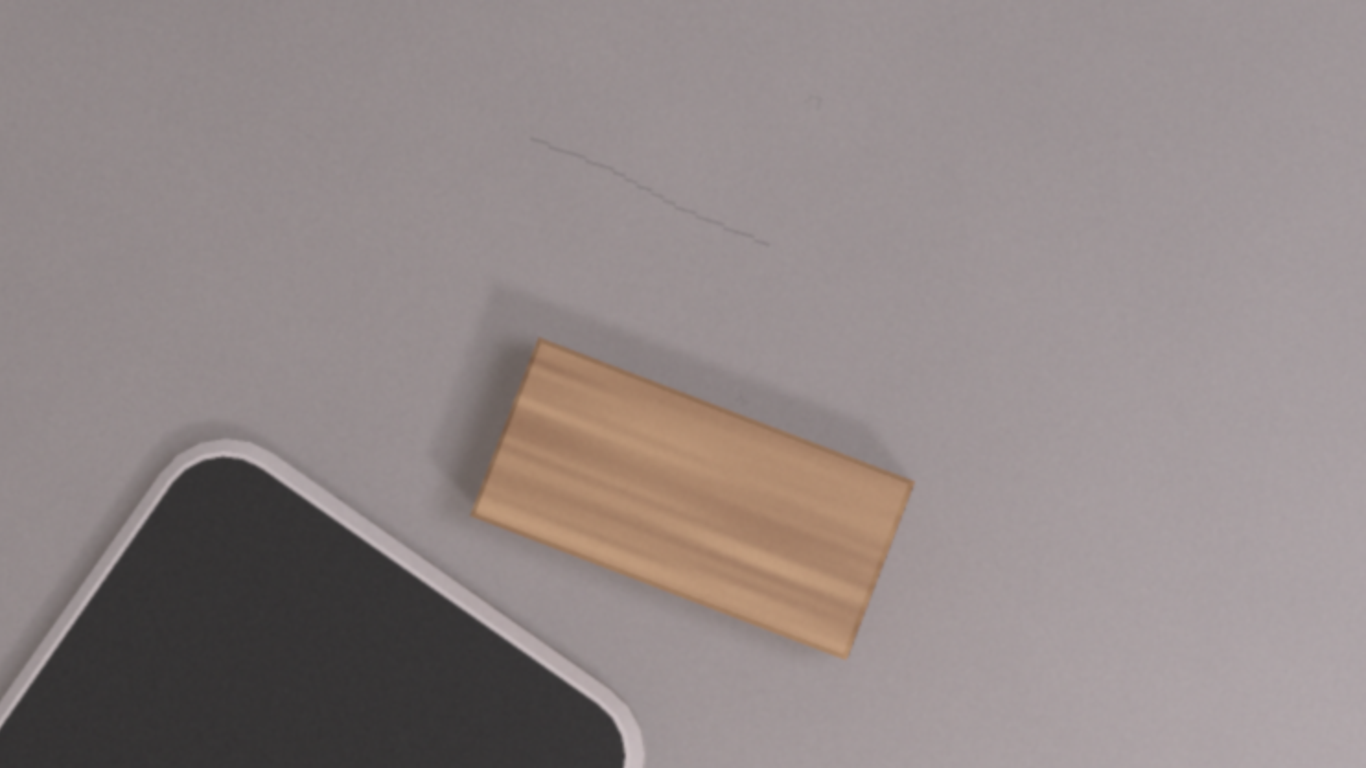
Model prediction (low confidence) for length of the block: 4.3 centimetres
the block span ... 4.6 centimetres
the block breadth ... 2.2 centimetres
